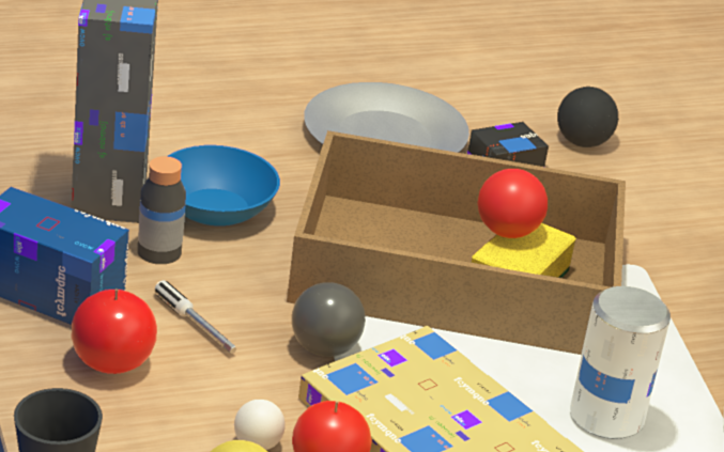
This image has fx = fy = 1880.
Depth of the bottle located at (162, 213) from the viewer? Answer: 1.76 m
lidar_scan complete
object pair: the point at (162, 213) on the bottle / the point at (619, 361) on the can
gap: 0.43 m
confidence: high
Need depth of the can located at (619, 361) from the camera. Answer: 1.52 m
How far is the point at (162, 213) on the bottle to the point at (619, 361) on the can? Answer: 0.43 m
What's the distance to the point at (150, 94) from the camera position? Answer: 1.72 m
